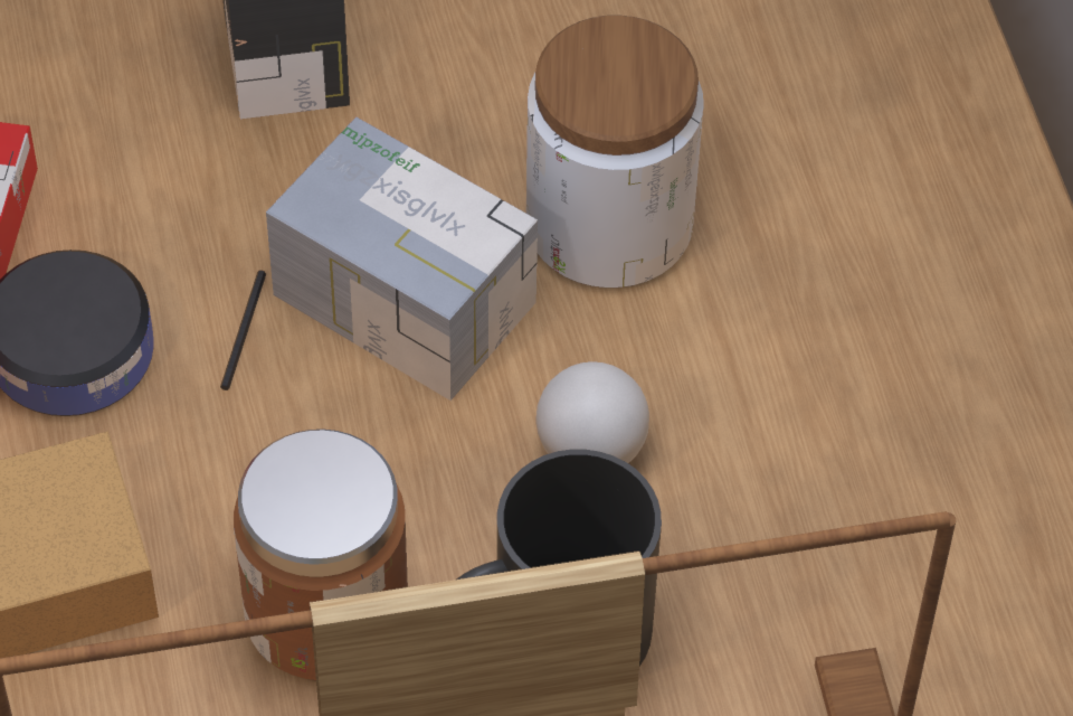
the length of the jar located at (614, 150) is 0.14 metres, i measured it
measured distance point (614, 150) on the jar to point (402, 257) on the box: 0.12 metres
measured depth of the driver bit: 1.64 metres
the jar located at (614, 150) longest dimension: 0.14 metres
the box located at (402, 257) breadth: 0.13 metres
